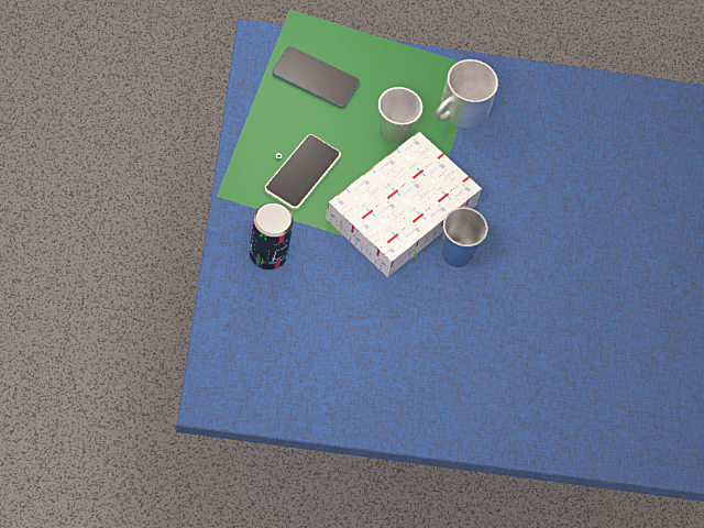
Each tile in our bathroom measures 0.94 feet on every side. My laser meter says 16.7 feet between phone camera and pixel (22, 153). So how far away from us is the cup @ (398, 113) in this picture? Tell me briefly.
That's 14.3 feet.
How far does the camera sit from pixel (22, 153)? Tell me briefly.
According to the information above, 16.7 feet.
